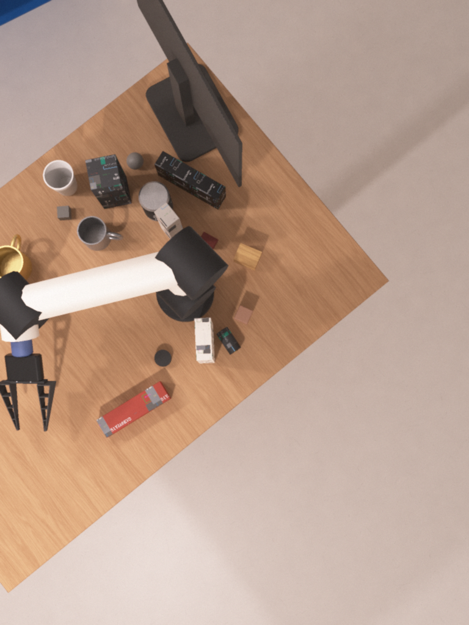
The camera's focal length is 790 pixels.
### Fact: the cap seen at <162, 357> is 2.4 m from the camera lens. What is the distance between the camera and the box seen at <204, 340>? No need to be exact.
2.2 m

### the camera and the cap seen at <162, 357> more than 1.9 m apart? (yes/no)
yes

